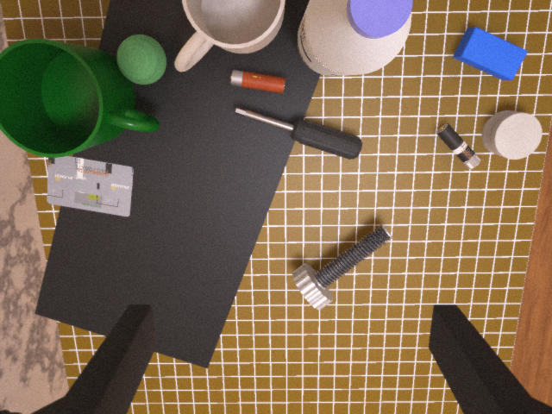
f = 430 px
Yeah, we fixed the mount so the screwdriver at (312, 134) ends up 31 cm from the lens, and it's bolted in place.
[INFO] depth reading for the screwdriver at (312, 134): 31 cm
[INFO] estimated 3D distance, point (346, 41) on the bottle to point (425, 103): 16 cm
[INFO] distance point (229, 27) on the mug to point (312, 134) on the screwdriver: 9 cm
